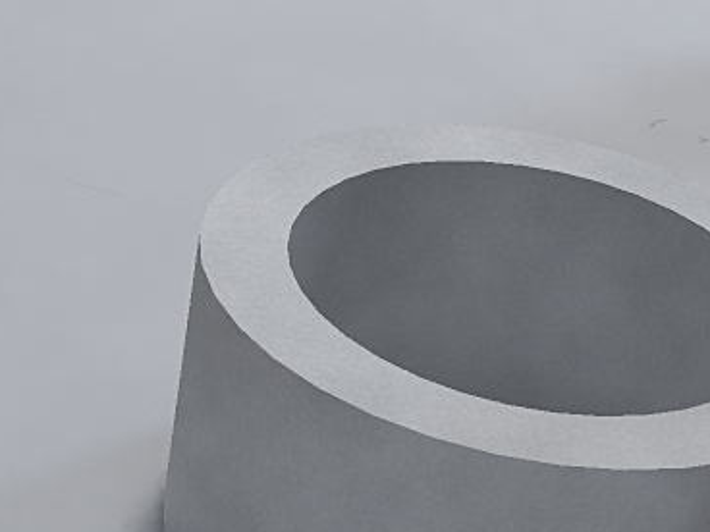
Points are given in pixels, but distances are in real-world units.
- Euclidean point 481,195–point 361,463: 84 millimetres
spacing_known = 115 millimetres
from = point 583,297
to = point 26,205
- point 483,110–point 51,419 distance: 162 millimetres
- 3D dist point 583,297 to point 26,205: 115 millimetres
